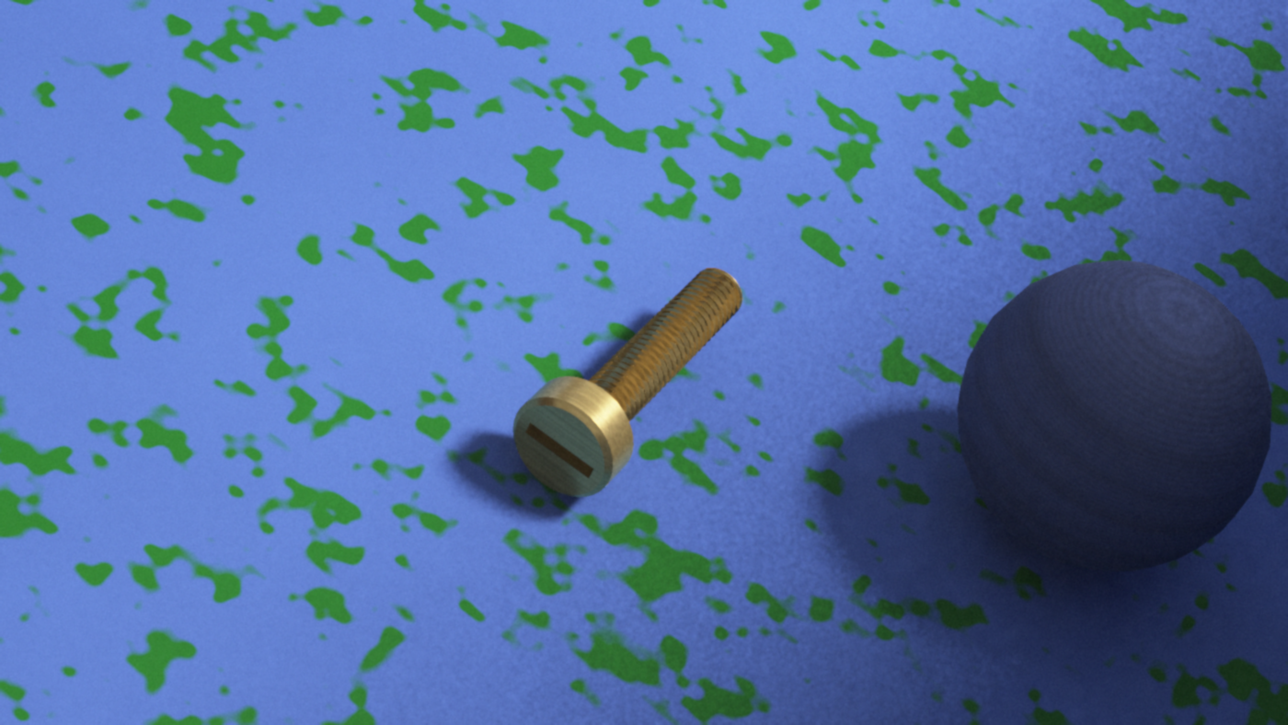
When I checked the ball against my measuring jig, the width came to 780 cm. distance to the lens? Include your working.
780 cm can't be right, so I'll go by the picture.
True size ~ 4.2 cm
Edge pixels: (958, 415), (1270, 415)
Apparent size = 1270 - 958 = 312 px
Focal length ~ 3010 px
Depth = focal length * true size / apparent size = 3010 * 4.2 / 312 = 40.5 cm
